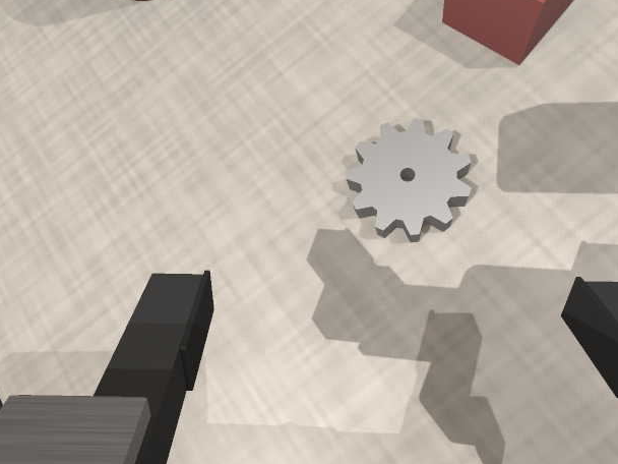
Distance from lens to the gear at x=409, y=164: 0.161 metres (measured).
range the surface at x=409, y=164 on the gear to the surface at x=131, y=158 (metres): 0.117
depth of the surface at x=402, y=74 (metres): 0.182
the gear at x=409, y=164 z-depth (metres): 0.161
